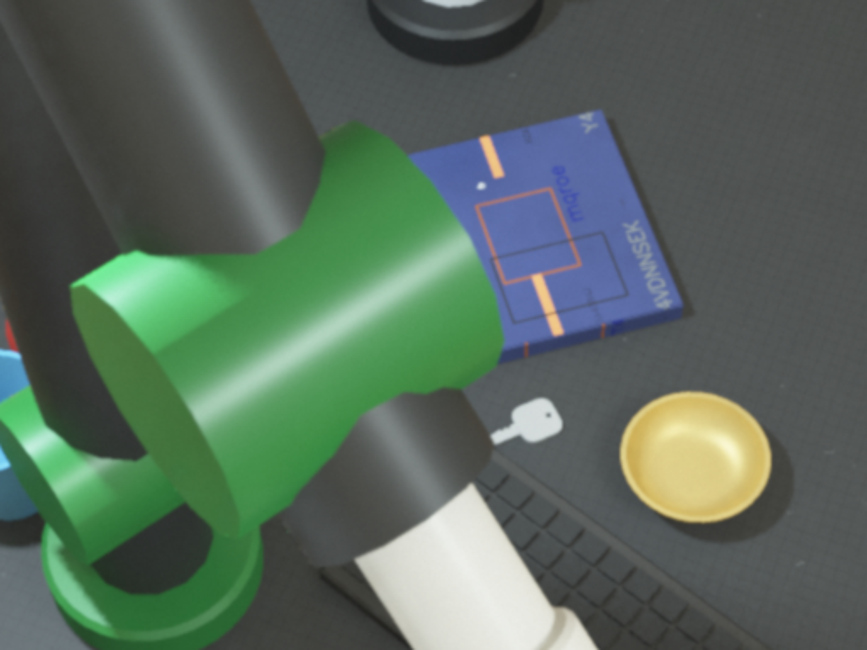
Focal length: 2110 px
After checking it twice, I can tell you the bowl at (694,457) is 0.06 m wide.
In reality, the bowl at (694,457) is 0.06 m wide.
